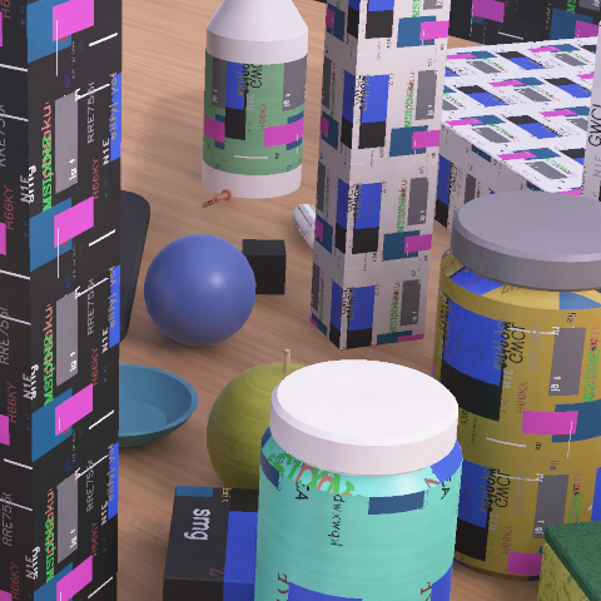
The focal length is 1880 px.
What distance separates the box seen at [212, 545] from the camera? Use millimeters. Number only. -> 733
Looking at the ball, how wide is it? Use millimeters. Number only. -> 55
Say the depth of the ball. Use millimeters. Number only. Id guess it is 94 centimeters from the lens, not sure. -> 921
